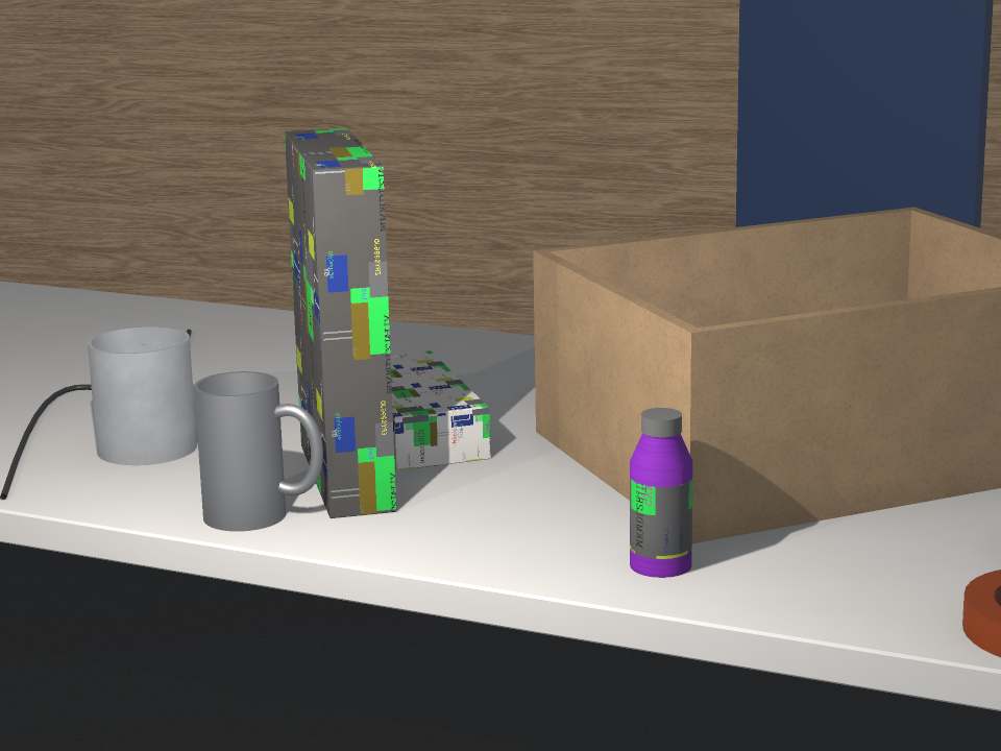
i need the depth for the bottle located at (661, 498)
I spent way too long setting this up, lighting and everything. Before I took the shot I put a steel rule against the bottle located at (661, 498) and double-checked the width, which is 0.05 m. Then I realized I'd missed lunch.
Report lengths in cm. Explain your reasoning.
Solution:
True size: about 5.0 cm (as stated)
Edge pixels: (630, 492), (691, 492)
Size in pixels = 691 - 630 = 61 px
Focal length: about 1890 px
Distance = focal length * true size / size in pixels = 1890 * 5.0 / 61 = 154.9 cm
